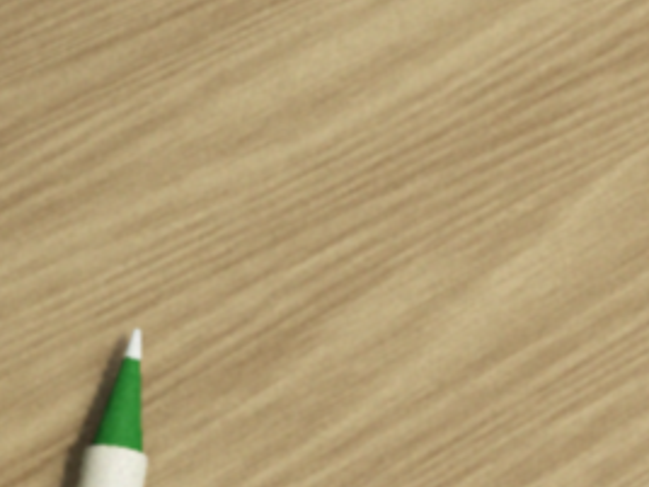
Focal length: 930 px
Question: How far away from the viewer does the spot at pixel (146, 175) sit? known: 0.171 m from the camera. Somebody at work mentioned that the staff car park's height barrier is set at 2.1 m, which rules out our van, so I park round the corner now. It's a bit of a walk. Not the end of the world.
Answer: 0.171 m

